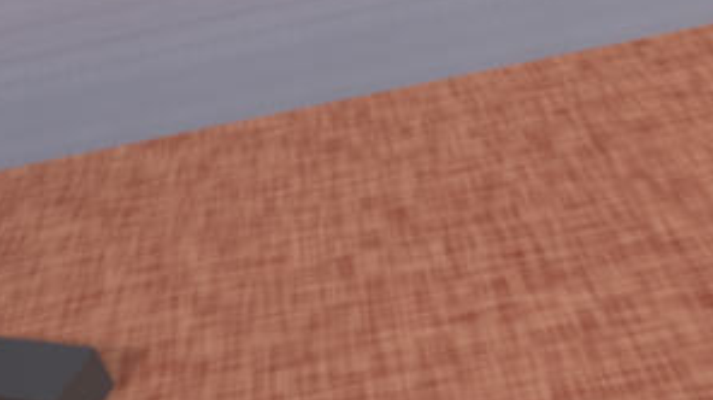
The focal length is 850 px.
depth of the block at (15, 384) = 338 mm
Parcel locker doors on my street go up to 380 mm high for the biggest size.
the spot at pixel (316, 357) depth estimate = 351 mm
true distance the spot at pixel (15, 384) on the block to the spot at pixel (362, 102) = 271 mm
